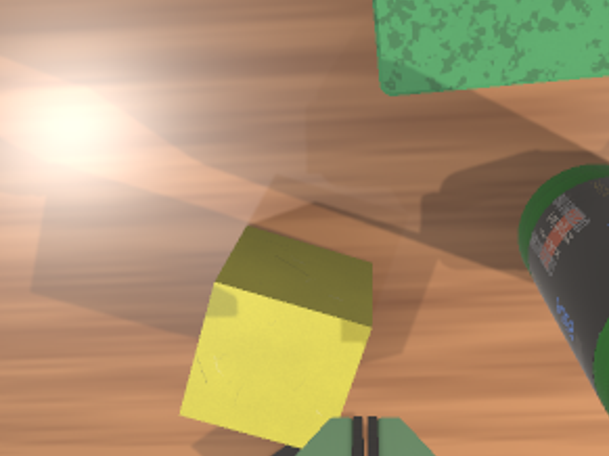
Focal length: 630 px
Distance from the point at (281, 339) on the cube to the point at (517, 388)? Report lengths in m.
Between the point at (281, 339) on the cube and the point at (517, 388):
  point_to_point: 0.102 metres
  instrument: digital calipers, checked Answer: Based on your figure, 0.102 metres.
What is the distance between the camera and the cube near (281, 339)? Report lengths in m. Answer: The camera is 0.181 metres from the cube near (281, 339).
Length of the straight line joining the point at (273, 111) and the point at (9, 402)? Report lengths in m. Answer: 0.153 metres
